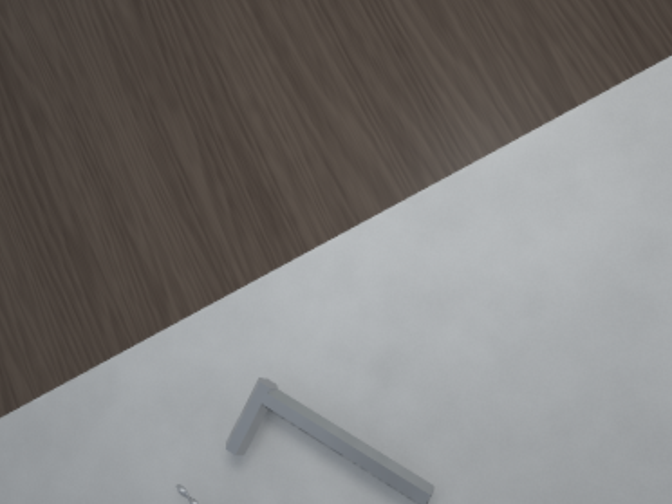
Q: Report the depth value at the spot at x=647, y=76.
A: roughly 0.199 m
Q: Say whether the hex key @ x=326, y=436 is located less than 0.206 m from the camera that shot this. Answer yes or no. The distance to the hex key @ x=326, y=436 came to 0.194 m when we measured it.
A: yes
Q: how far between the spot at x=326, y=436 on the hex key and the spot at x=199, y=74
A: roughly 0.853 m
